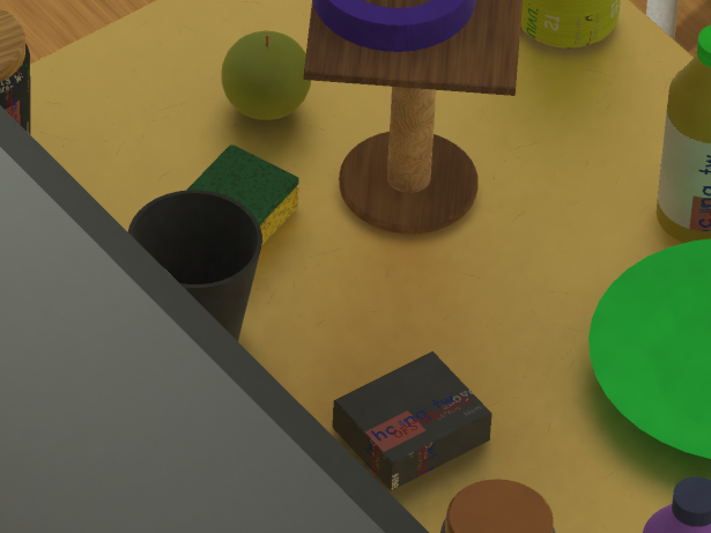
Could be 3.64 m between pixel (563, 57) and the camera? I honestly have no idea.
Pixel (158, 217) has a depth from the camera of 3.8 m.
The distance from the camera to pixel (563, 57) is 4.03 m.
